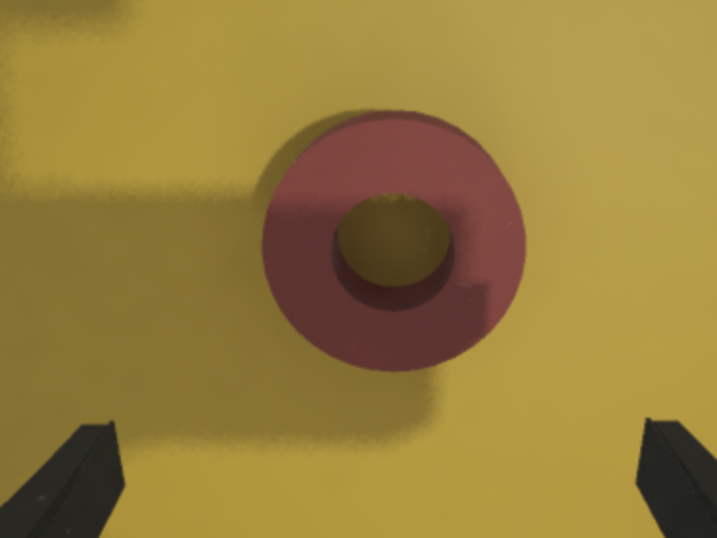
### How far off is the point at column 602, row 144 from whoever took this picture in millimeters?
Roughly 192mm

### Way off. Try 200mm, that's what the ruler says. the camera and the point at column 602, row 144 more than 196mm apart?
Yes

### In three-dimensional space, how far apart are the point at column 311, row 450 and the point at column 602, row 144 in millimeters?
Roughly 132mm

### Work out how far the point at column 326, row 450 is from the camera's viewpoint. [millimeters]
Roughly 238mm

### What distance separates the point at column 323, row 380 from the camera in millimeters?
Roughly 229mm

